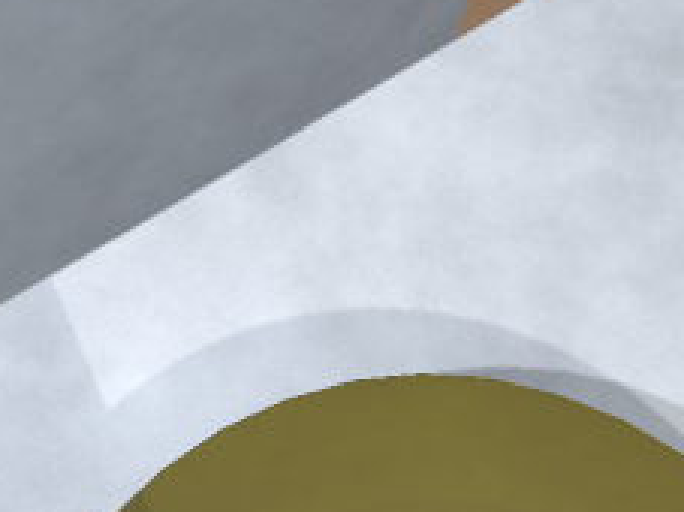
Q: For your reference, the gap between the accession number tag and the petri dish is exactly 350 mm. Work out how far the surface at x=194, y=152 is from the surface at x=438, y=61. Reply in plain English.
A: The straight-line distance between the surface at x=194, y=152 and the surface at x=438, y=61 is 599 mm.
